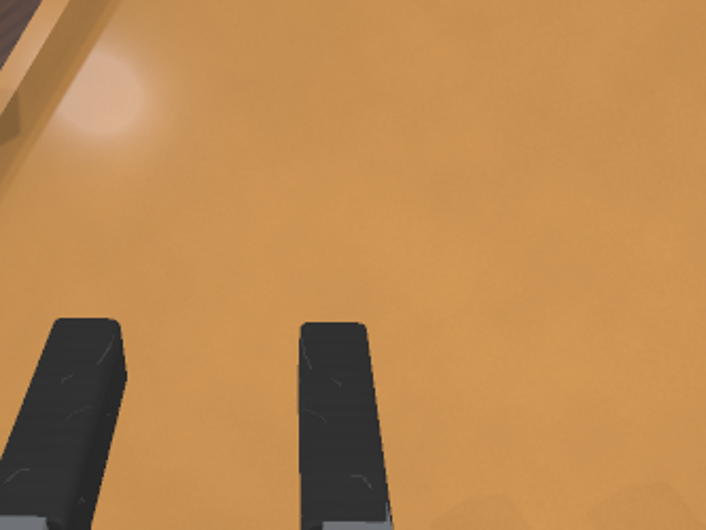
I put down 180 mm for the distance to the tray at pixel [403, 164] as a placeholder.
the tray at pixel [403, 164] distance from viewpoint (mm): 191
